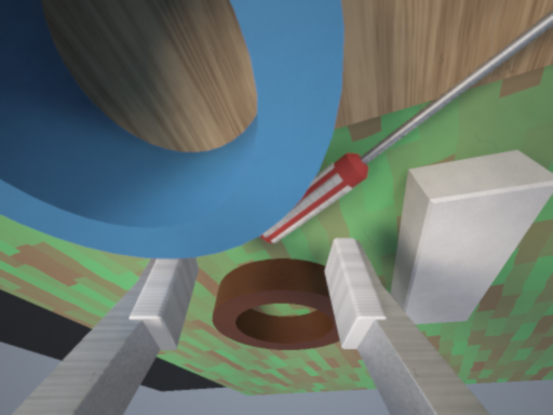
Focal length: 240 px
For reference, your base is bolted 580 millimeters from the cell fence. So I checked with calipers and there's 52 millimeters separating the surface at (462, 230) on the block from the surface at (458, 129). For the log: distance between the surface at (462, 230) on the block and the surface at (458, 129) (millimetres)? 52 millimeters
